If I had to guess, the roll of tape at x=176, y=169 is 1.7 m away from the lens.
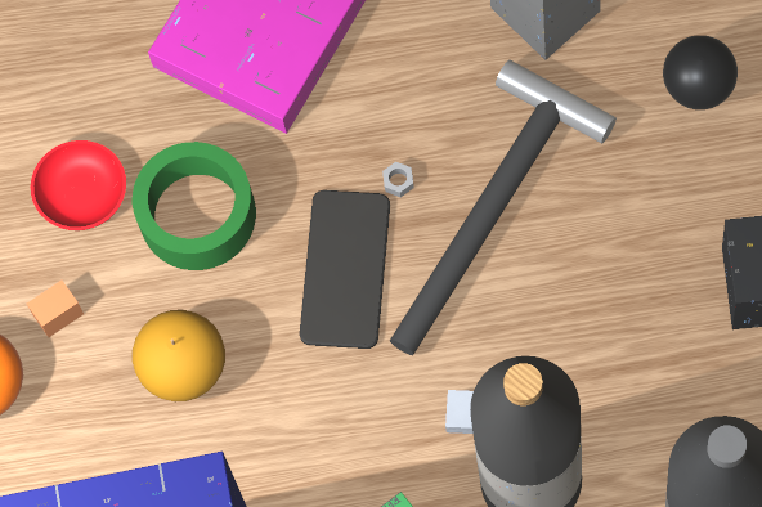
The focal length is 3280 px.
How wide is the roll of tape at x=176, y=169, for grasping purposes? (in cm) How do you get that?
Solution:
Distance from the camera ≈ 286.3 cm
Edges: (138, 225), (250, 187)
Apparent size = √((250 - 138)² + (225 - 187)²) = 118 px
Real size = distance from the camera × apparent size / focal length = 286.3 × 118 / 3280 = 10.3 cm
